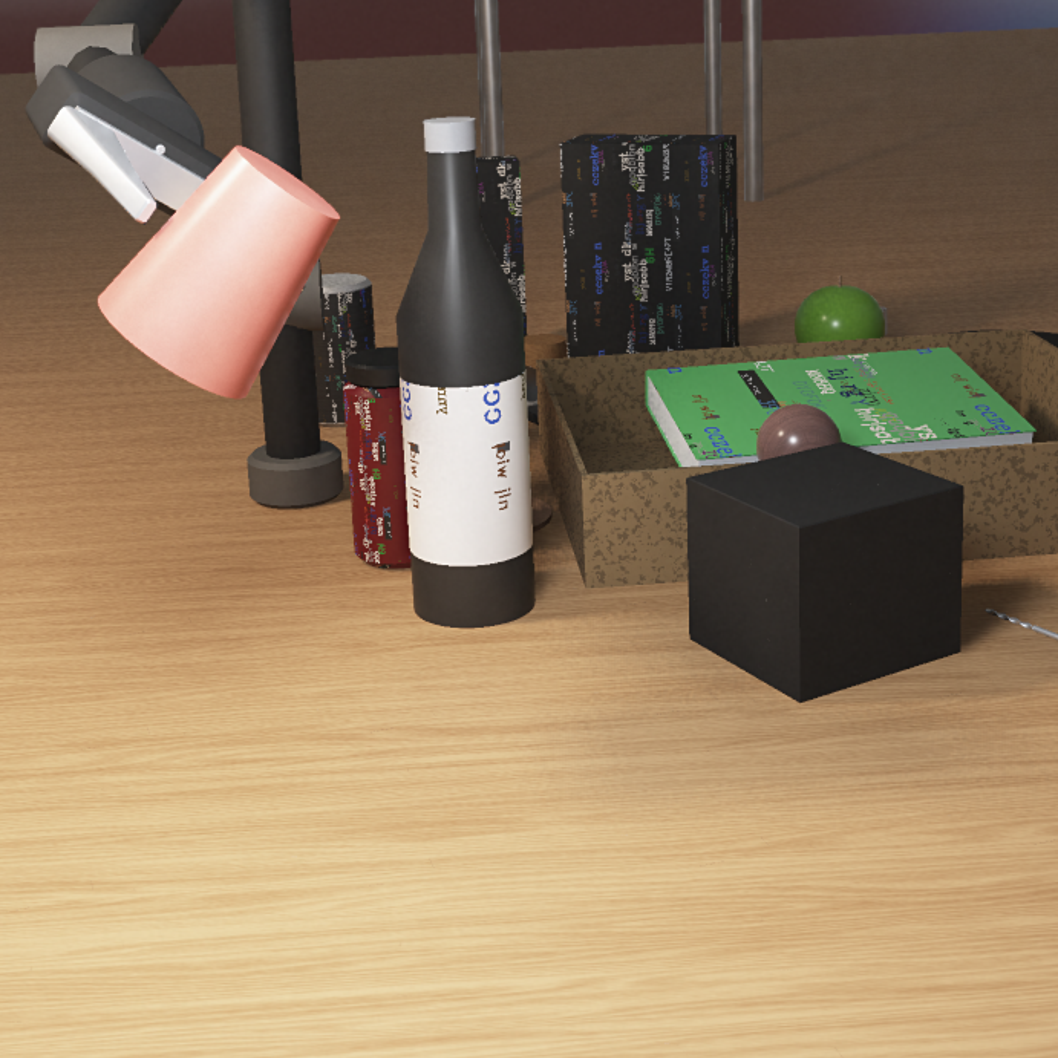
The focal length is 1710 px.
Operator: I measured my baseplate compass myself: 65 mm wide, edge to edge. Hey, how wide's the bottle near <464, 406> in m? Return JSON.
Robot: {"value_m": 0.073}
